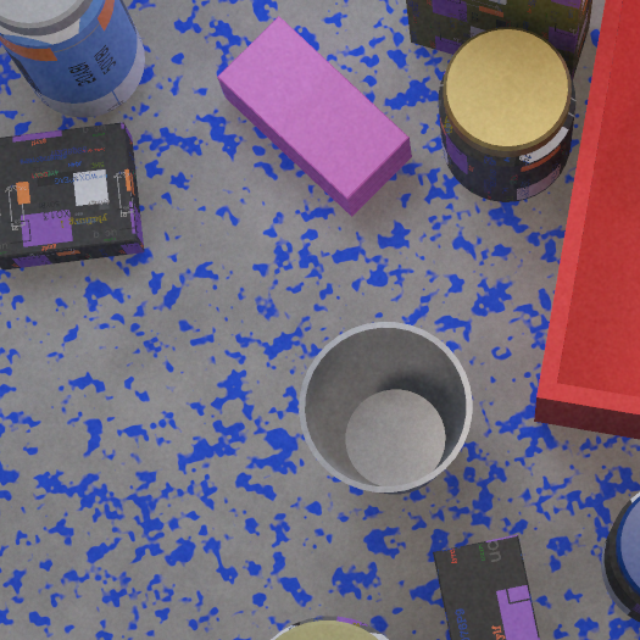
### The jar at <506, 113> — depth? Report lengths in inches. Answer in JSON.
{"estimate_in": 41.9}

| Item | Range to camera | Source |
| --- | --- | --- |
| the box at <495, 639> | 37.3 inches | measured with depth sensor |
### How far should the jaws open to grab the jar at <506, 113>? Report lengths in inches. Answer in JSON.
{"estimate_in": 2.7}

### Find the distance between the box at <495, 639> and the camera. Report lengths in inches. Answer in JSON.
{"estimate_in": 37.3}

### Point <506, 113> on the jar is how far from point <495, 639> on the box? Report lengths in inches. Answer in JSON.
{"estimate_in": 11.3}

